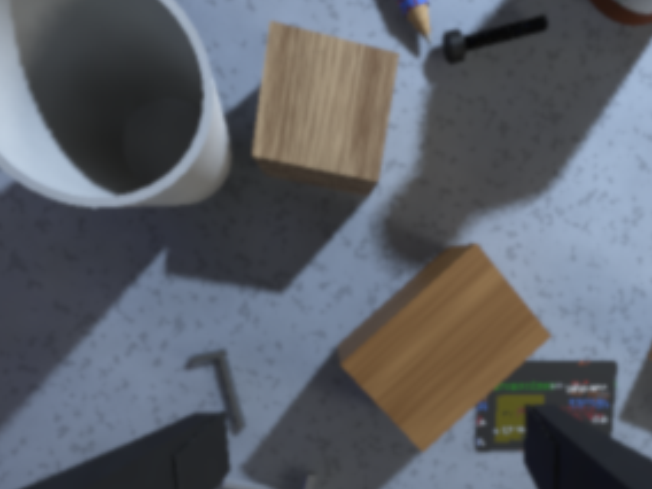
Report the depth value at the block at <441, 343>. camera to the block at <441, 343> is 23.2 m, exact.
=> About 23.2 centimetres, going by the photo. Is 23.2 m a typo?
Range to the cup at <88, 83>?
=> About 25.5 centimetres.
